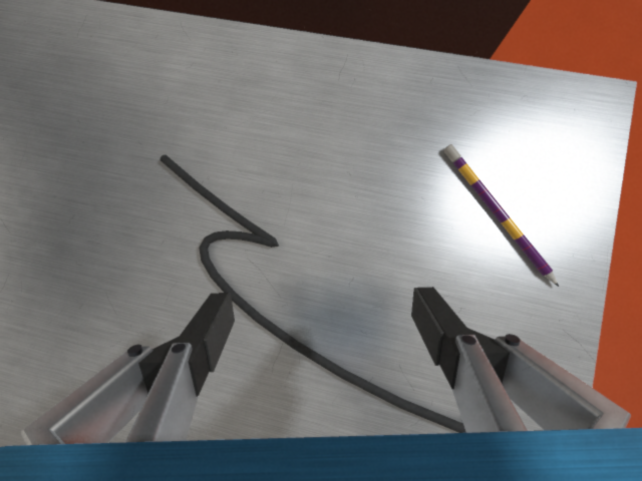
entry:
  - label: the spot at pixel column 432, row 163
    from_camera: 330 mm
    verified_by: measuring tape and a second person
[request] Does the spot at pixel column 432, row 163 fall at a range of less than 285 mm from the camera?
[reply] no
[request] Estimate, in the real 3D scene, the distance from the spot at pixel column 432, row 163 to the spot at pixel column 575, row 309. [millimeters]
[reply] 204 mm
